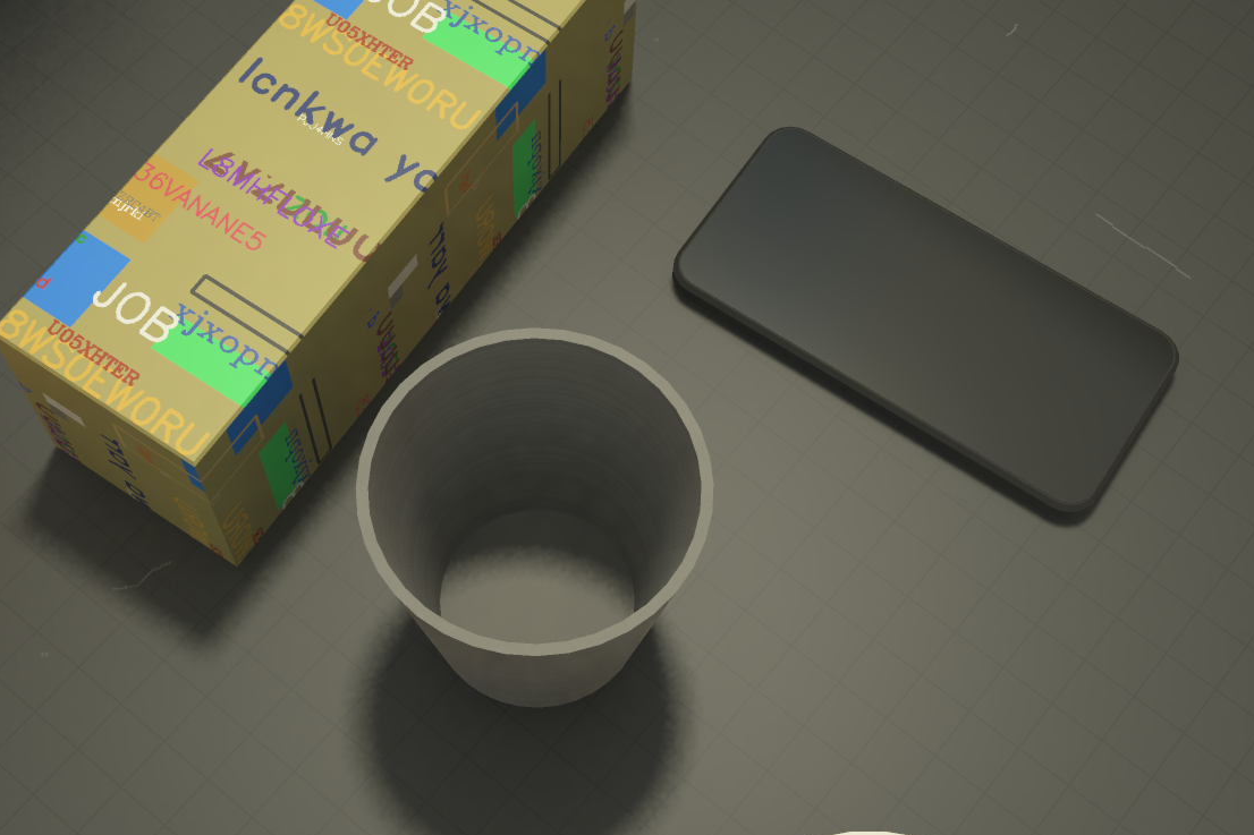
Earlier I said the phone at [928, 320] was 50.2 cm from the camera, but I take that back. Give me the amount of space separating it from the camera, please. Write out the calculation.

True span ~ 14.5 cm
Edge pixels: (722, 195), (1132, 439)
Span in pixels = sqrt((1132 - 722)**2 + (439 - 195)**2) = 477 px
Focal length ~ 1890 px
Distance = focal length * true span / span in pixels = 1890 * 14.5 / 477 = 57.5 cm
